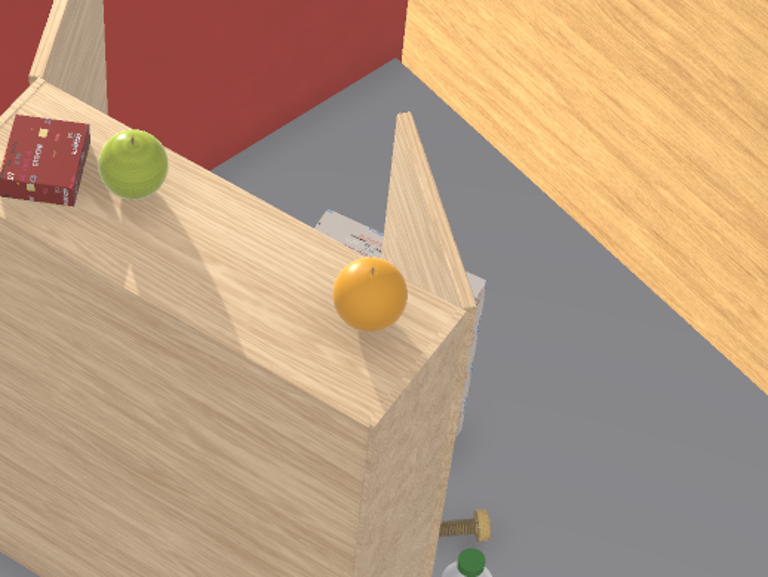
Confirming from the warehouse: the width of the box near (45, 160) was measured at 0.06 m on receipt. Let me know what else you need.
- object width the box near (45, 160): 0.06 m.
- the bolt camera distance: 2.32 m.
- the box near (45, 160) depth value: 1.86 m.
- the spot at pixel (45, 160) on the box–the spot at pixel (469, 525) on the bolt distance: 0.66 m.
